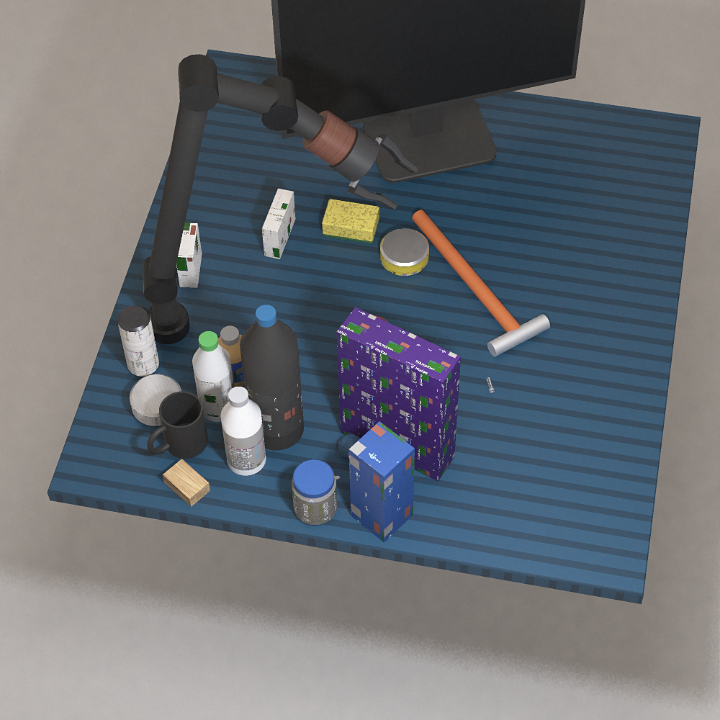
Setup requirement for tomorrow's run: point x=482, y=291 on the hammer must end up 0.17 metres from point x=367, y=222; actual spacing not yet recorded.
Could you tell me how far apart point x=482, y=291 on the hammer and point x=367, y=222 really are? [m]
around 0.24 metres

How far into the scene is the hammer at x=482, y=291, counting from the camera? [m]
around 2.84 metres

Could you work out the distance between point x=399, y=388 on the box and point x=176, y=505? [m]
around 0.42 metres

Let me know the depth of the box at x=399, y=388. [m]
around 2.51 metres

